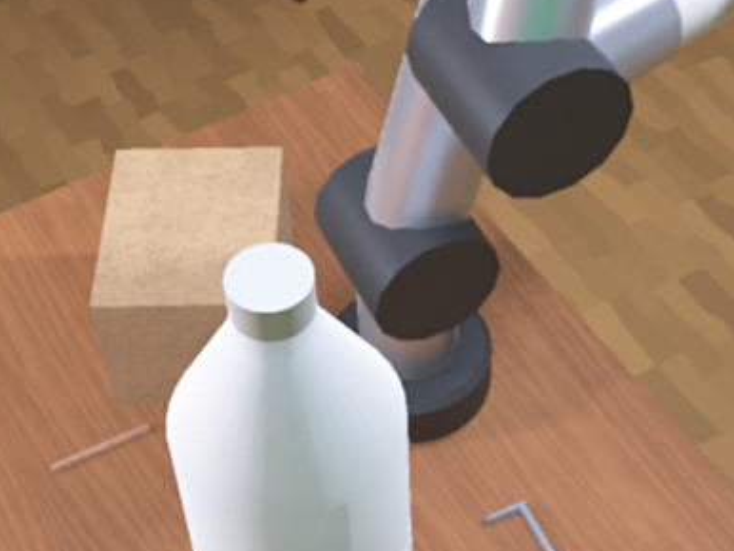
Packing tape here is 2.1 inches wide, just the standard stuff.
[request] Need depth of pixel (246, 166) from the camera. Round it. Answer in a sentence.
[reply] The z-distance from the camera to pixel (246, 166) is 35 inches.
